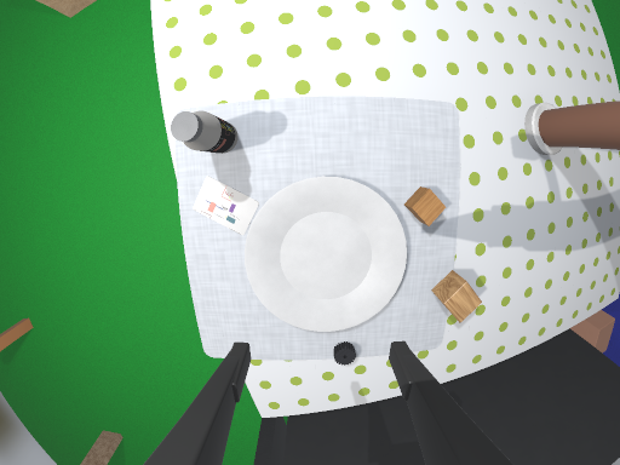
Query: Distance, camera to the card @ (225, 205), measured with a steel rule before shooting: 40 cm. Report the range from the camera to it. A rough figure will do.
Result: 40 cm
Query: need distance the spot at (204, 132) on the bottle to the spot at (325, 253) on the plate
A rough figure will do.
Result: 23 cm
